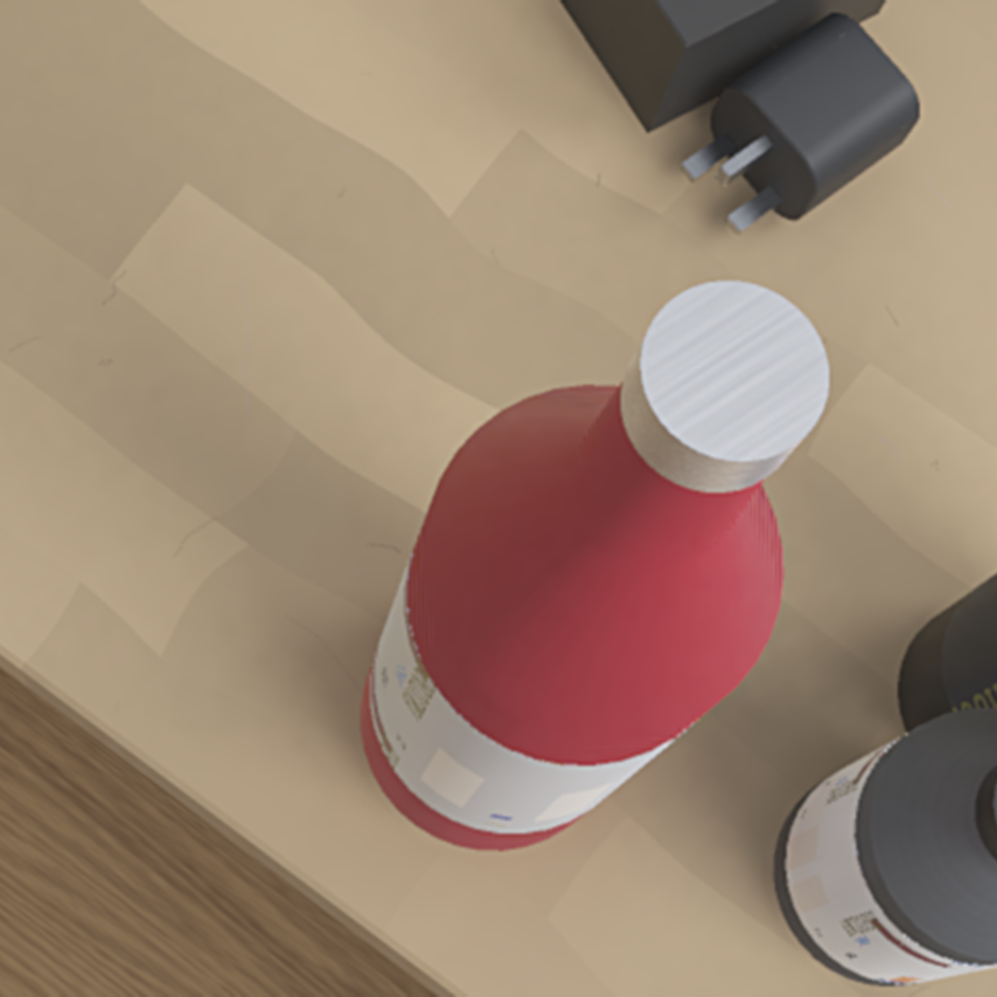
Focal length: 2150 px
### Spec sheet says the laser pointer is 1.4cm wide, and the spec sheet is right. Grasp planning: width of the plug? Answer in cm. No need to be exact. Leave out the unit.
4

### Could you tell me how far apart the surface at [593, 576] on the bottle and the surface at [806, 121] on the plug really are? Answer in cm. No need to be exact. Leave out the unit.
29

